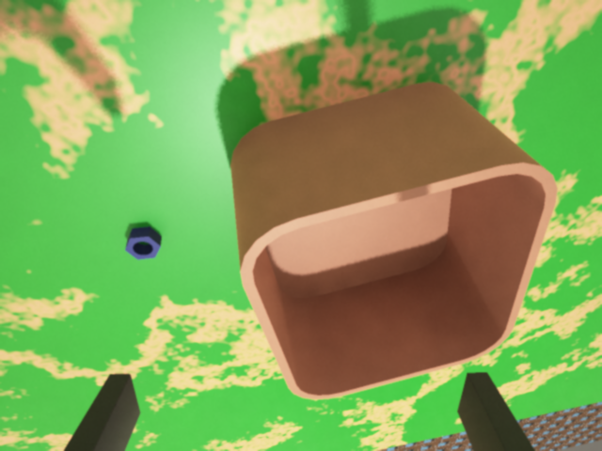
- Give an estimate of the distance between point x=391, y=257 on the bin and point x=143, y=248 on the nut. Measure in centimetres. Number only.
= 15
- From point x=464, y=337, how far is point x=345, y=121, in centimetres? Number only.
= 15
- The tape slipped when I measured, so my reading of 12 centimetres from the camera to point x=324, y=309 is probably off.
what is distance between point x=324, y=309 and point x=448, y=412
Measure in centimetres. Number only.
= 31
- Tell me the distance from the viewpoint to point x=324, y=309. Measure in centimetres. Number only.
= 27
